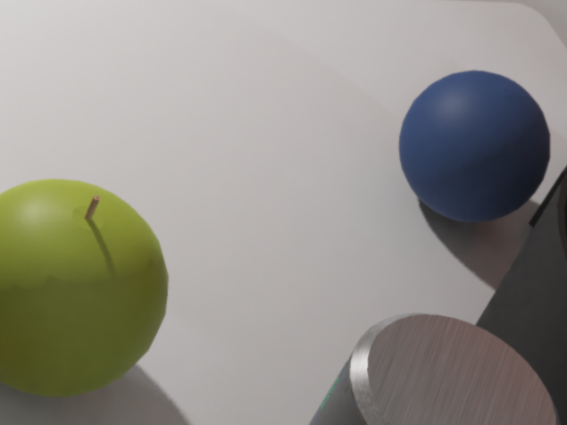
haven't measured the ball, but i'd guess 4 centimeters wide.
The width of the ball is 6.6 centimeters.
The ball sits 77 centimeters from the camera.
